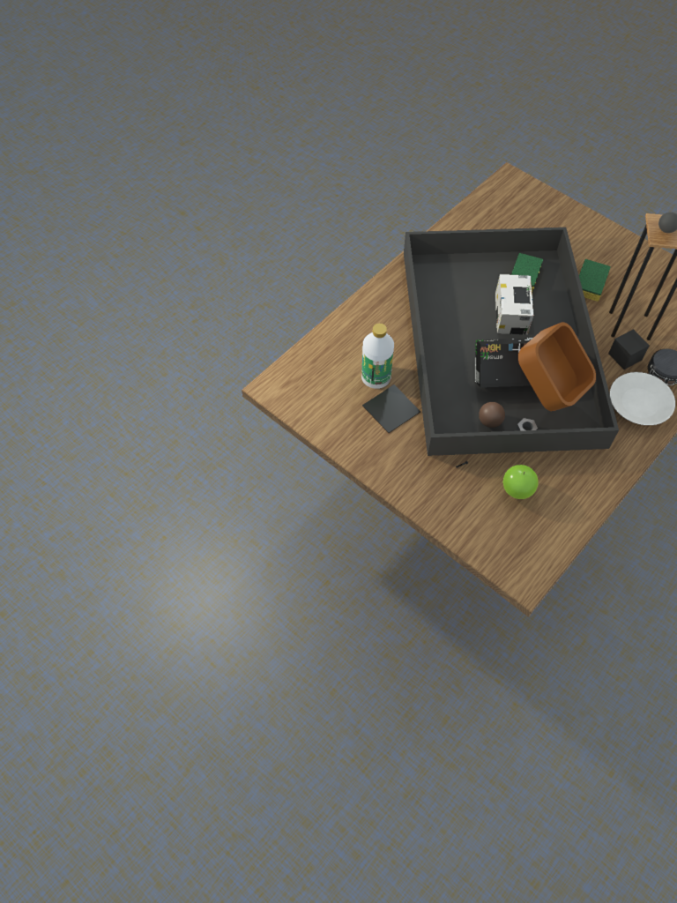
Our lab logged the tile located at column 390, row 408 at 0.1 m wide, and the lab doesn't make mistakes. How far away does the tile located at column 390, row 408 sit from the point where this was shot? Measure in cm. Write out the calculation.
Physical span ≈ 10.0 cm (from the question)
Opposite edges: (374, 419), (407, 398)
Span in pixels = √((407 − 374)² + (419 − 398)²) = 39 px
Focal length ≈ 850 px
Depth = focal length × physical span ÷ span in pixels = 850 × 10.0 ÷ 39 = 217.9 cm
